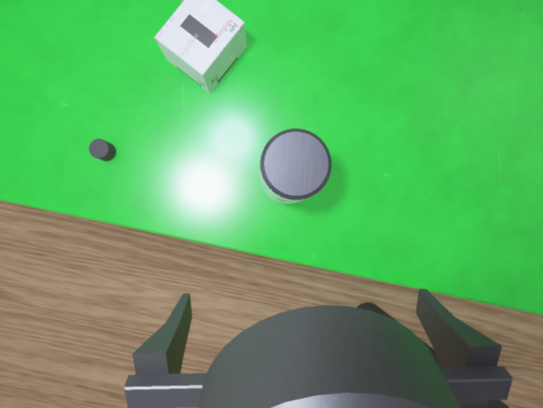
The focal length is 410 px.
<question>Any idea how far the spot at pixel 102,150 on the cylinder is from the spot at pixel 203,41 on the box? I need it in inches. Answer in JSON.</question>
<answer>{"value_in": 6.5}</answer>
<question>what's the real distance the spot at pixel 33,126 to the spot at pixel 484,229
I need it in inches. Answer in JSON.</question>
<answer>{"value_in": 21.9}</answer>
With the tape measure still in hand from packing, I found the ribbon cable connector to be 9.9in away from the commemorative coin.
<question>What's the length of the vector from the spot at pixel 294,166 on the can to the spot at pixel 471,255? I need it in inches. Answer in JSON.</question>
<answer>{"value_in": 10.8}</answer>
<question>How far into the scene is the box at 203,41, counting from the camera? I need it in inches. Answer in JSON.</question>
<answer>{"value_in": 16.7}</answer>
